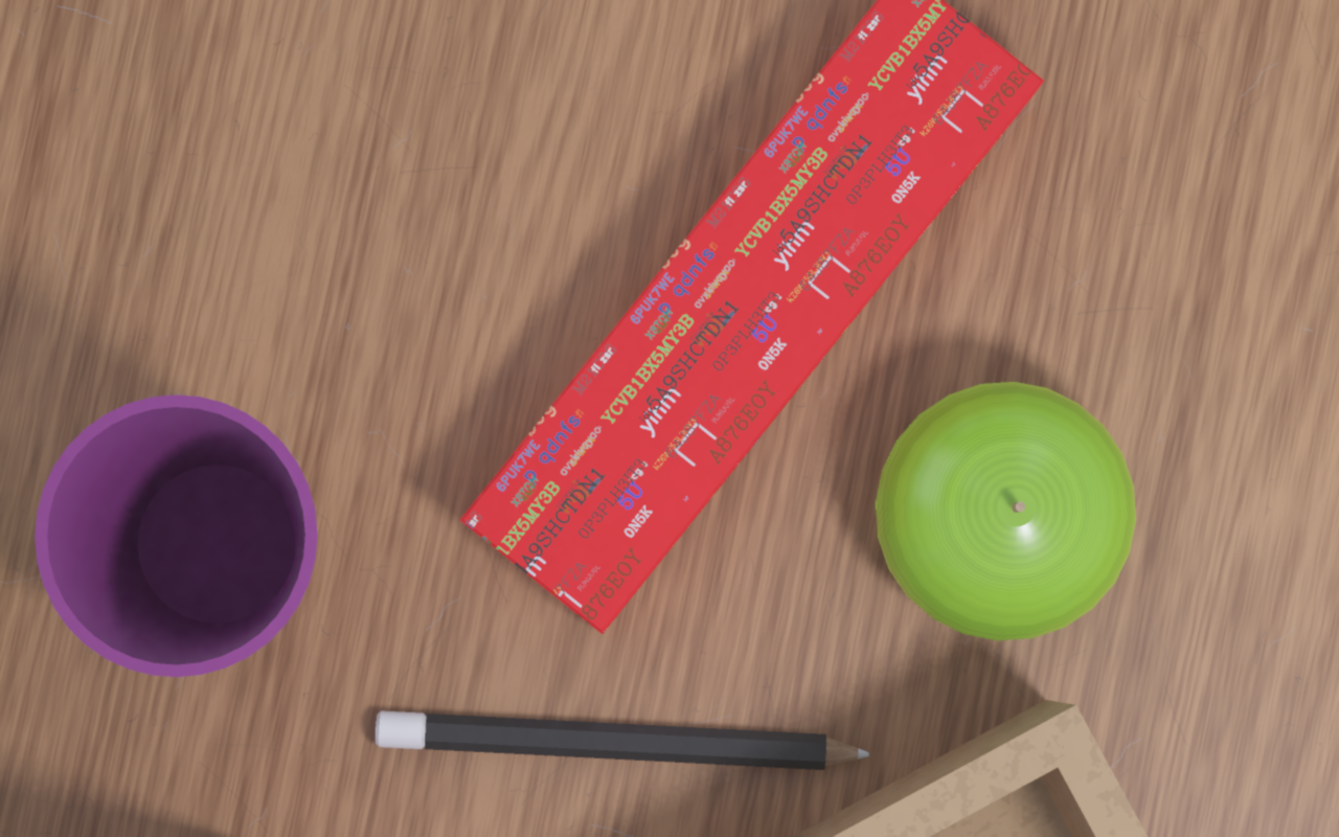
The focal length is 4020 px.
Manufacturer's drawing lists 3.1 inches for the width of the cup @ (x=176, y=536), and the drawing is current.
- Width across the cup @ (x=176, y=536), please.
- 3.1 inches
